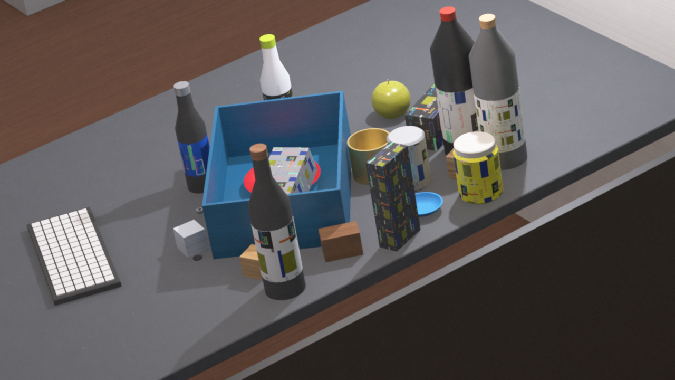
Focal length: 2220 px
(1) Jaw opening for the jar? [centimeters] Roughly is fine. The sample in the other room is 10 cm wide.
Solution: About 8 cm across.
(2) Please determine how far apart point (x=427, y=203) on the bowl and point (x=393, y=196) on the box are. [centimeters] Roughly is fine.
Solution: Somewhere around 18 cm.
